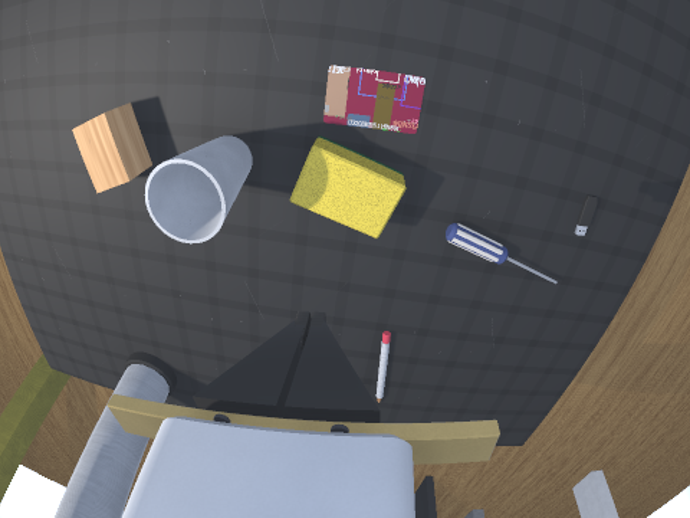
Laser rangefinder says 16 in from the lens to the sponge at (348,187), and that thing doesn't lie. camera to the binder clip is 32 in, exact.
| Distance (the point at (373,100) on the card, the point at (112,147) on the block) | 12 in. |
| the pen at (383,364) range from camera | 23.5 in. |
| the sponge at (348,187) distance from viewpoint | 16 in. |
